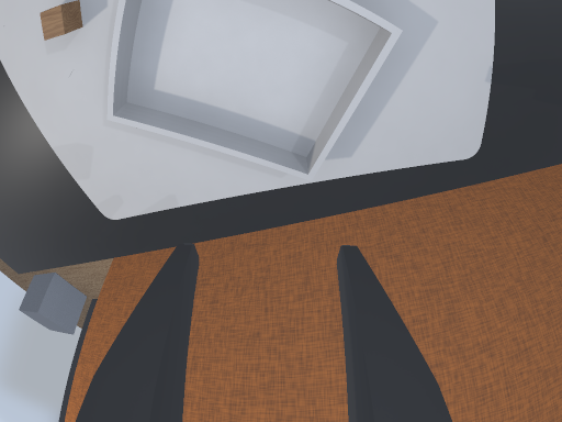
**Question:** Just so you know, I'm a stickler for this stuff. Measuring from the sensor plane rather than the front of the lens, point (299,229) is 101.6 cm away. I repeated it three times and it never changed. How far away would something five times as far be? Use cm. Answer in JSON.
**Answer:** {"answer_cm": 508}

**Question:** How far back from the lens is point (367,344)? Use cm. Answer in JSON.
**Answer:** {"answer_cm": 10.2}

